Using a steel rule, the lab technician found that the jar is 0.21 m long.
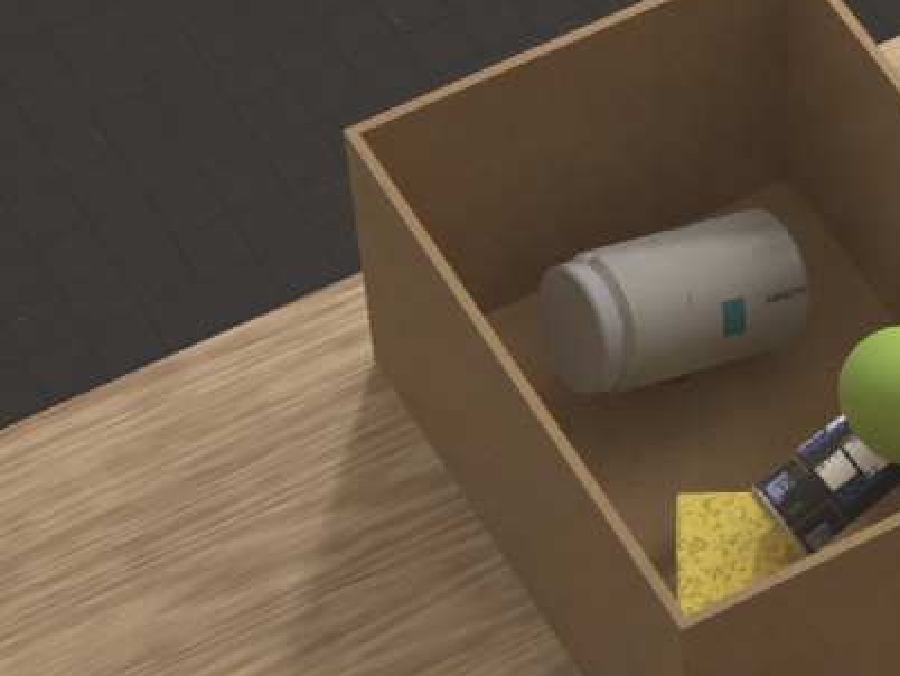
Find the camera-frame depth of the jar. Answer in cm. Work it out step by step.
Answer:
True size ≈ 21.0 cm (given)
Edge pixels: (542, 339), (805, 264)
Apparent size = √((805 - 542)² + (339 - 264)²) = 273 px
Focal length ≈ 4260 px
Depth = focal length · true size / apparent size = 4260 · 21.0 / 273 = 327.7 cm
